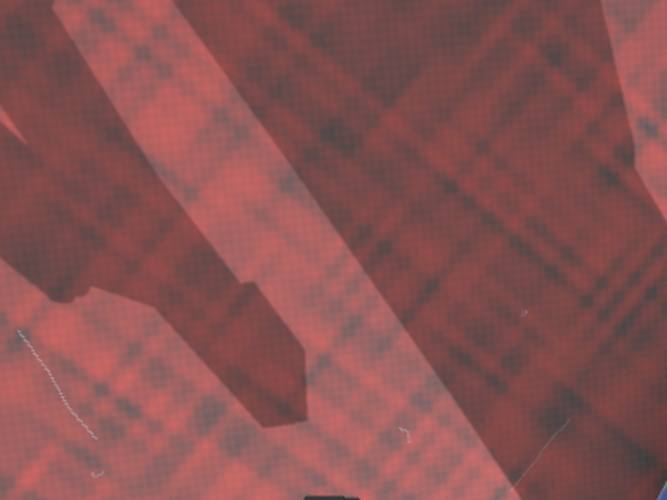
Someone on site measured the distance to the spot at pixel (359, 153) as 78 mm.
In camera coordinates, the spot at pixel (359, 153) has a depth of 78 mm.
